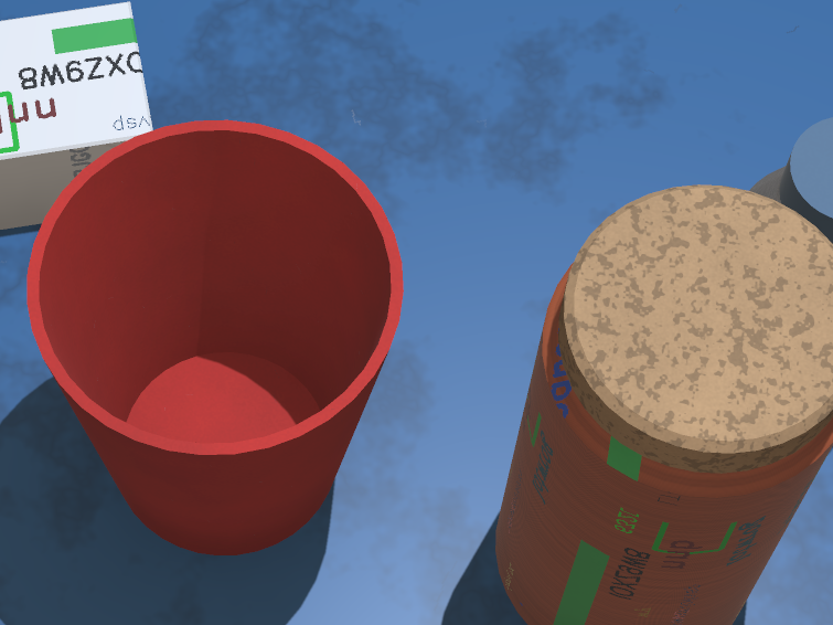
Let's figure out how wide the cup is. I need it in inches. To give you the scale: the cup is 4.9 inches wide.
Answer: 4.9
